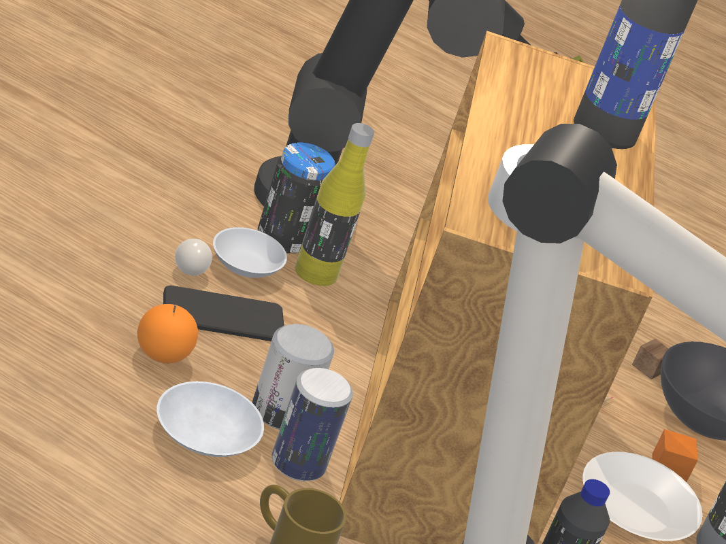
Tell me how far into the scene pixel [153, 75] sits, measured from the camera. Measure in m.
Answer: Approximately 2.68 metres
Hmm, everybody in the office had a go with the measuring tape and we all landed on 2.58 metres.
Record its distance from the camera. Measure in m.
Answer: 2.58 metres
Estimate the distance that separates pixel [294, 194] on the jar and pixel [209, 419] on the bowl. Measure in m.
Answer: Approximately 0.38 metres
